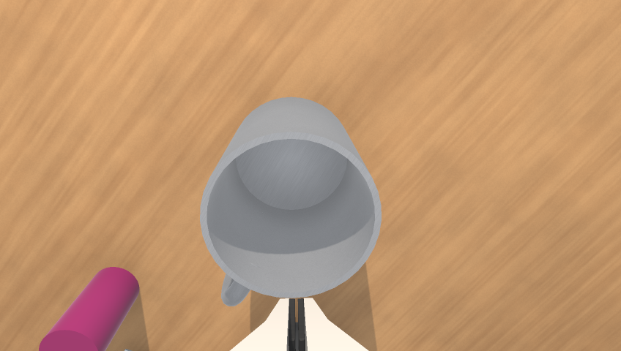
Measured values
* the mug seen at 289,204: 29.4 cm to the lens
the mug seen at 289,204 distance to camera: 29.4 cm
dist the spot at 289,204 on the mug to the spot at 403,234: 8.7 cm
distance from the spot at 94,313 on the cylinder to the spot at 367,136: 20.7 cm
